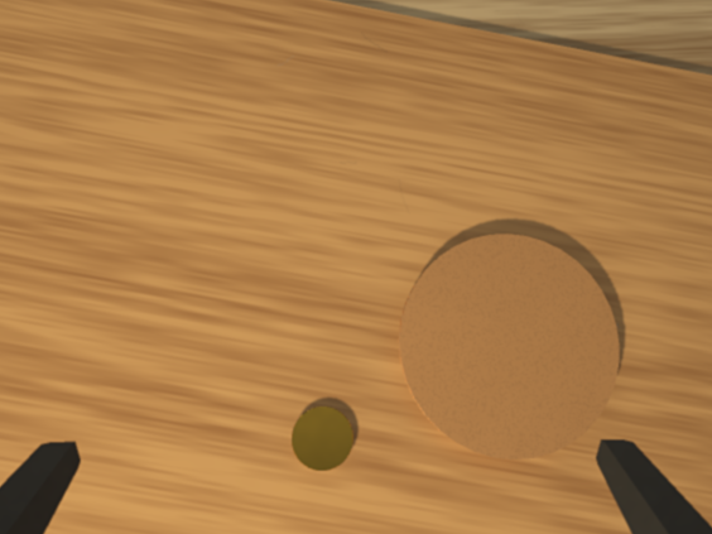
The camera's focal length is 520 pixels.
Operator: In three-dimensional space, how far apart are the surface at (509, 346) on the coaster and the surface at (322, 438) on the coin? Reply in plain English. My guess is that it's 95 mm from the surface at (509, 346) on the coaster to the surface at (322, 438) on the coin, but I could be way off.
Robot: Around 80 mm, point to point.
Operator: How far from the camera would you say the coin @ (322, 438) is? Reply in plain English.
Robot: 196 mm from the camera.
